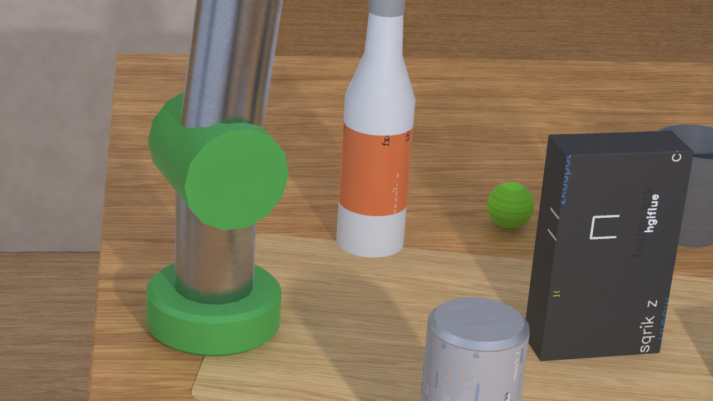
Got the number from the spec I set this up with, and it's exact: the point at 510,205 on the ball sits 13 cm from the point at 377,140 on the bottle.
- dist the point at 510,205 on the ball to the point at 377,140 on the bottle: 13 cm
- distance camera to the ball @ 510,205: 106 cm
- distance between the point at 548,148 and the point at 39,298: 130 cm
